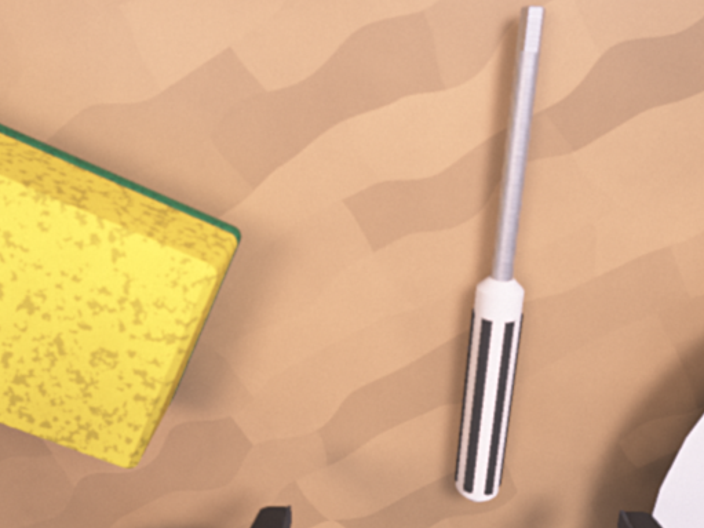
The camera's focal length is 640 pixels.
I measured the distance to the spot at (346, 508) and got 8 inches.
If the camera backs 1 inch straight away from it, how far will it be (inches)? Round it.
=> 9
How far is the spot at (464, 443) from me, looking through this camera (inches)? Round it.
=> 7
